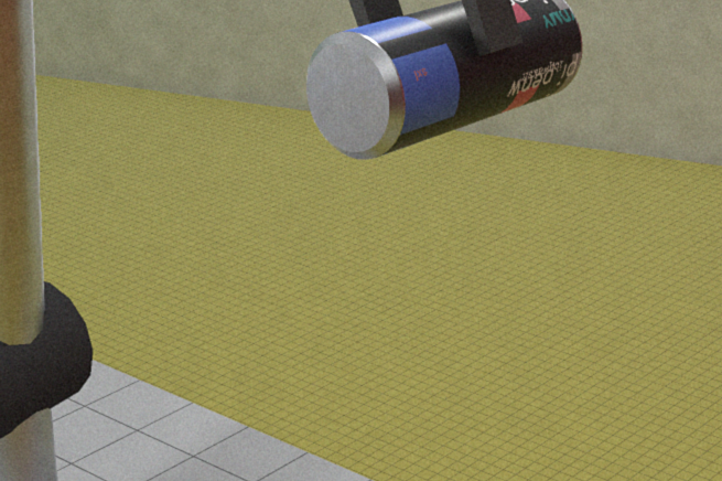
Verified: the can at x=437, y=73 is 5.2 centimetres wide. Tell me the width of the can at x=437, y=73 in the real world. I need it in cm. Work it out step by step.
Real size ~ 5.2 cm (from the question)
Answer: 5.2 cm
